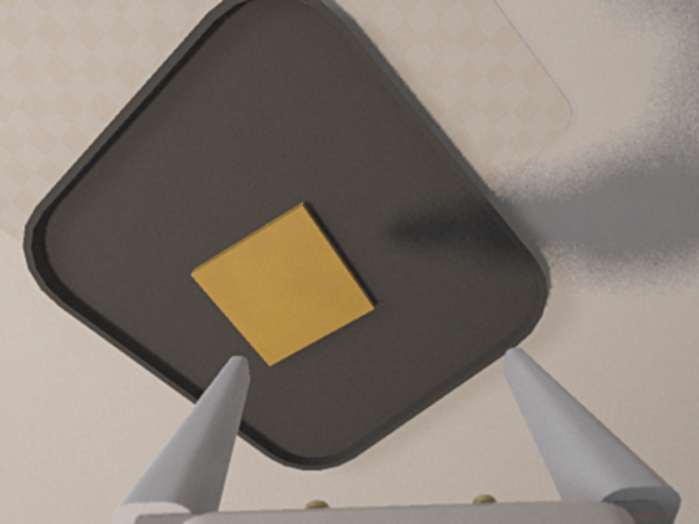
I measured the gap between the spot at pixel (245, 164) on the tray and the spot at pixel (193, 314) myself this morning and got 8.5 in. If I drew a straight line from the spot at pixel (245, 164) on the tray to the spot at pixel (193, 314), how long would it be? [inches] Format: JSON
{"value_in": 8.5}
